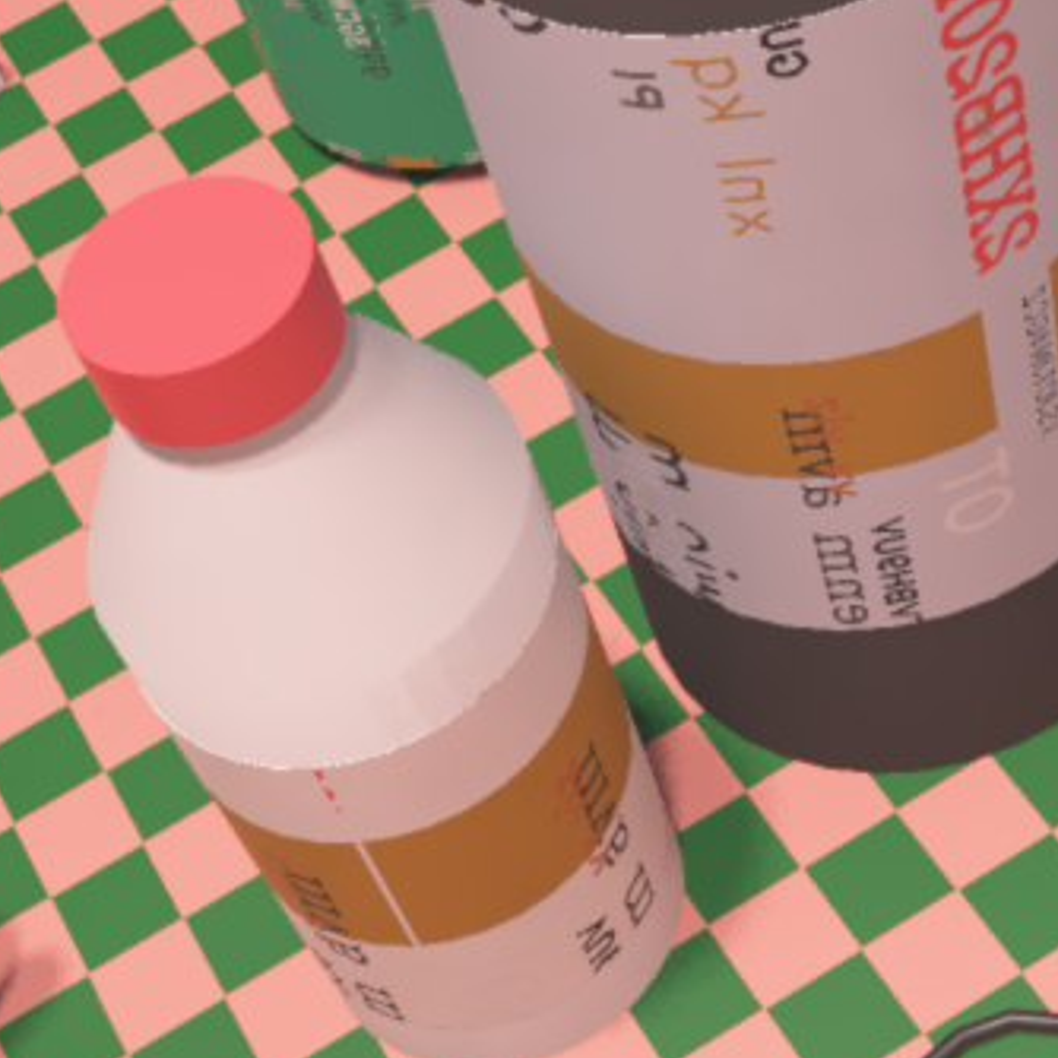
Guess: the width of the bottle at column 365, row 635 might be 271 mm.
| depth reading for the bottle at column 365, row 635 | 315 mm |
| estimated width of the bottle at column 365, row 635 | 55 mm |
